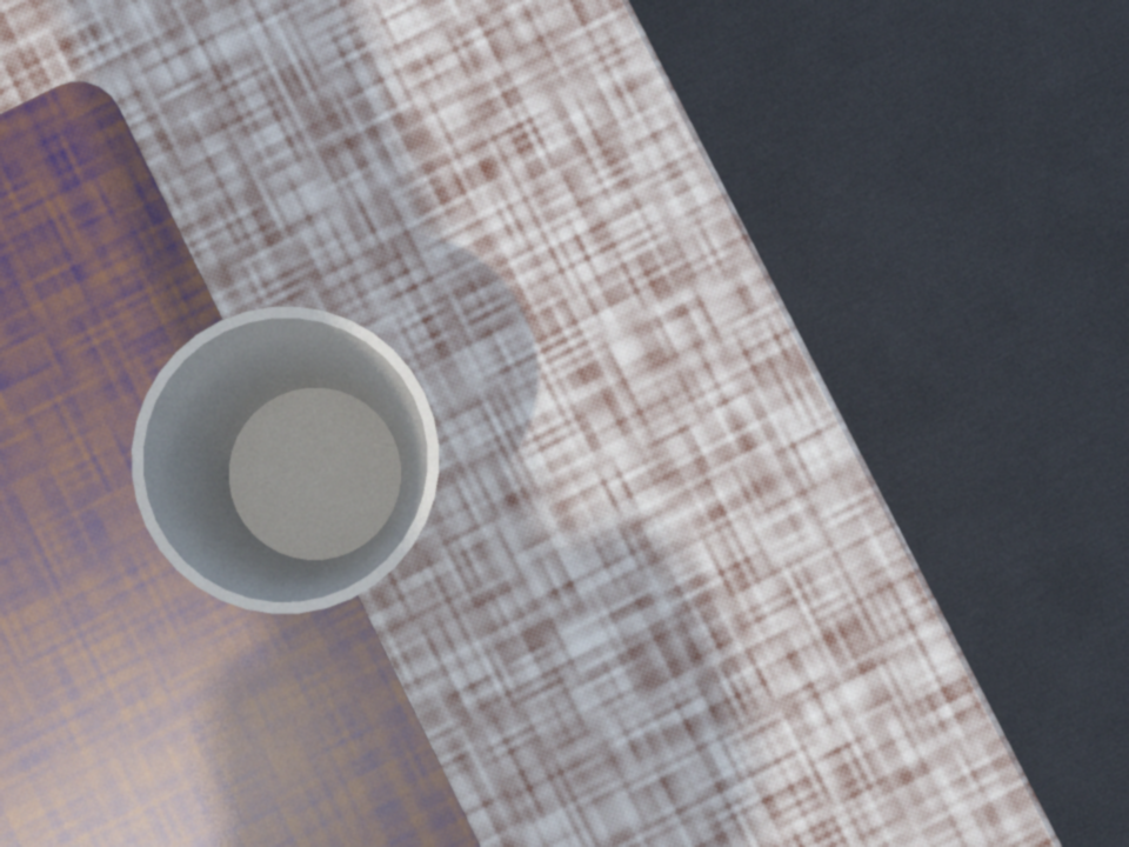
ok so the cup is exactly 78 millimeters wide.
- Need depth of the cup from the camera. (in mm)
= 756
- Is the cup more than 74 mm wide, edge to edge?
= yes
